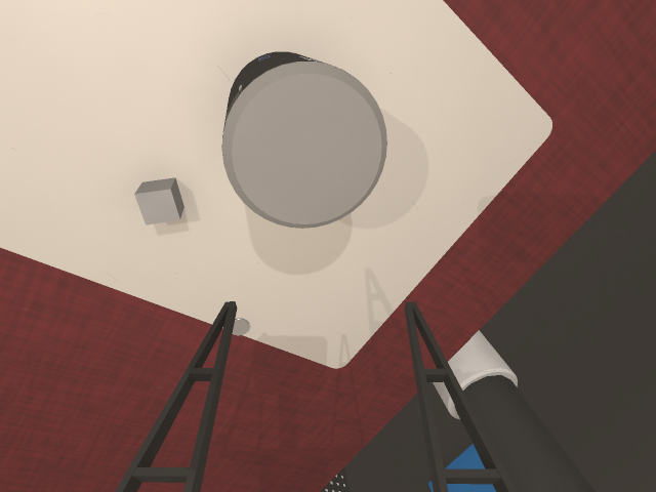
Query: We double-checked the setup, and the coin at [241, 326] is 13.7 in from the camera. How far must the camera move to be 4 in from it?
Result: 9.7 in.
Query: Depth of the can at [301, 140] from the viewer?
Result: ~6.4 in.
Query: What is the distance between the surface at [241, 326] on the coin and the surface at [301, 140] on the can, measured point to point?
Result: ~9.1 in.
